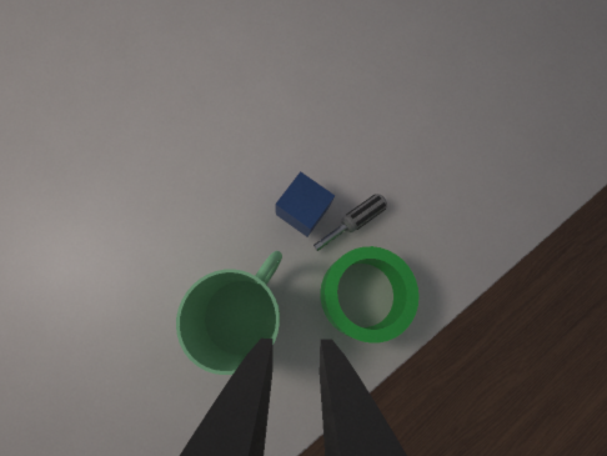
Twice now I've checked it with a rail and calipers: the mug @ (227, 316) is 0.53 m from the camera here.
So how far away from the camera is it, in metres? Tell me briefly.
The camera is separated from the mug @ (227, 316) by 0.53 m.
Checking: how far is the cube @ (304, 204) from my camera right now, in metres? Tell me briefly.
The z-distance from the camera to the cube @ (304, 204) is 0.51 m.
